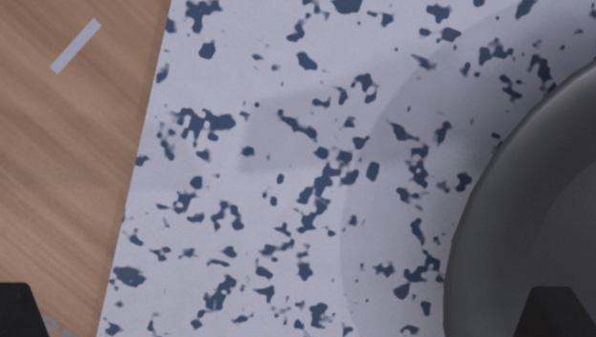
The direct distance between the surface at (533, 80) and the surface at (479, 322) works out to 8.5 centimeters.
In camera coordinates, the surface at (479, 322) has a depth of 15.8 centimeters.
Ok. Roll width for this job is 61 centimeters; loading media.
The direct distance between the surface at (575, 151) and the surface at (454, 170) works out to 4 centimeters.
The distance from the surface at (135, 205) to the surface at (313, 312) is 7.6 centimeters.
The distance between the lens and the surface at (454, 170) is 16.3 centimeters.
